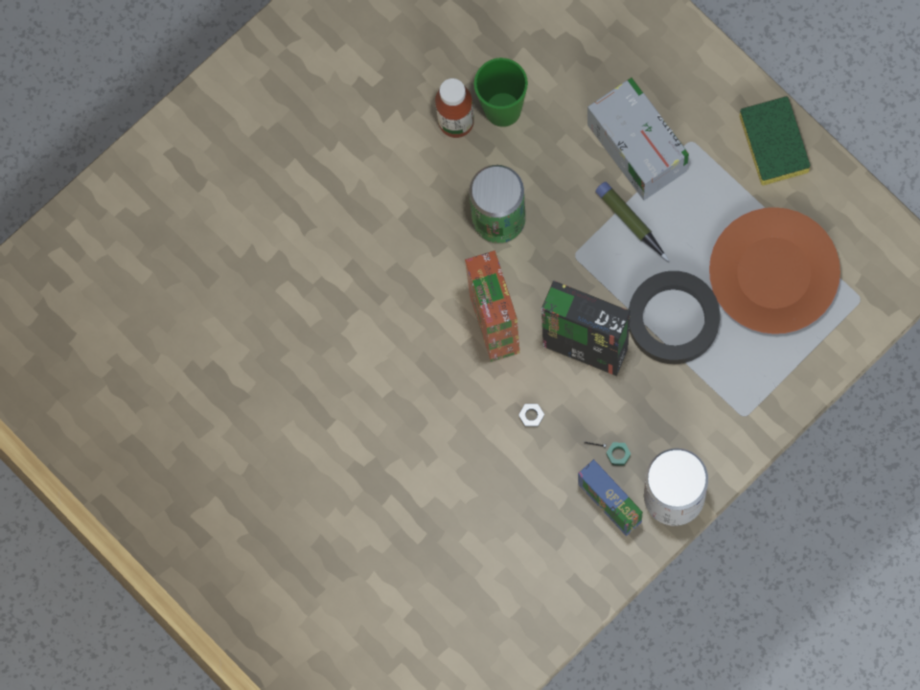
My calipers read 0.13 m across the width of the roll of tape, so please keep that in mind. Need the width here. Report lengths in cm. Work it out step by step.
True span ≈ 13.0 cm (given)
Answer: 13.0 cm
